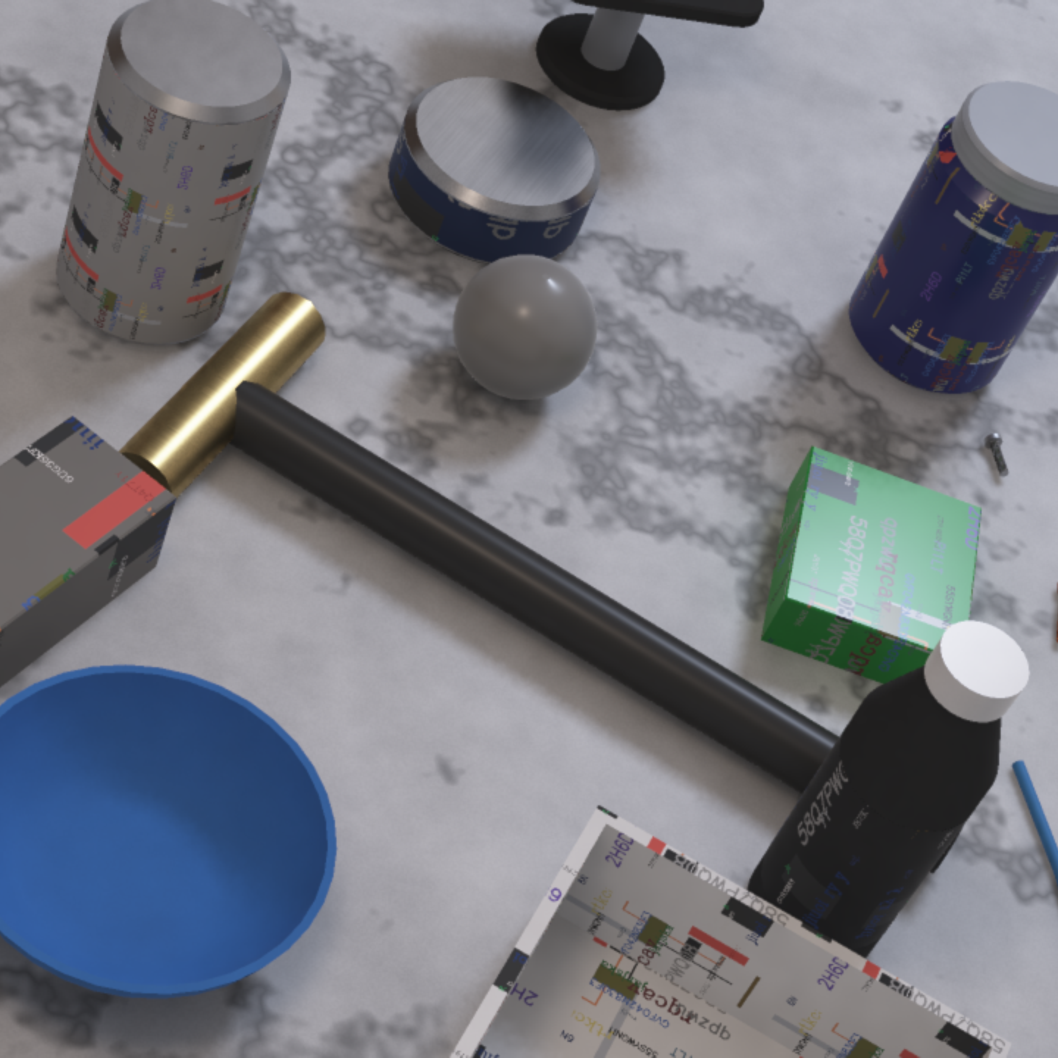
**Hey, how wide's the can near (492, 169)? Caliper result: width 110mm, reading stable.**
Based on your figure, 110mm.

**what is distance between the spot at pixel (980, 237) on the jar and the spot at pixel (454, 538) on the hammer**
Straight line: 343mm.

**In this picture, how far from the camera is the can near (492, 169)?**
The camera is 1441mm from the can near (492, 169).

